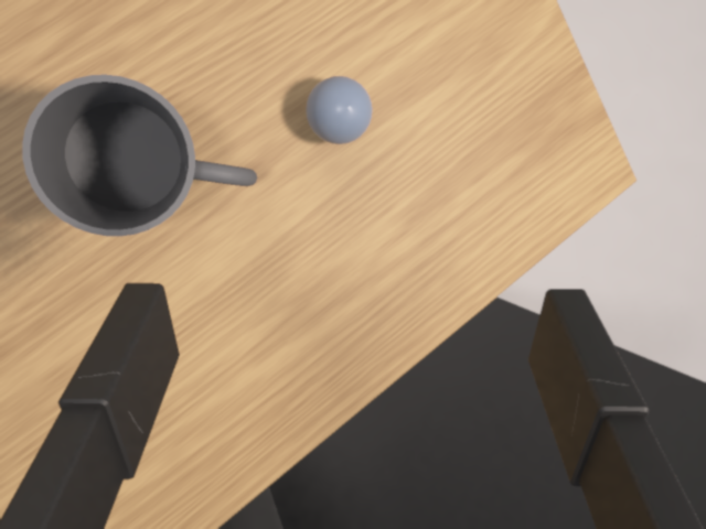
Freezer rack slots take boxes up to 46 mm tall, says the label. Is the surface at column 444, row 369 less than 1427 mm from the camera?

yes

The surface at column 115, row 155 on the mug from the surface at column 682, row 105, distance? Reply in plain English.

Approximately 1315 mm.

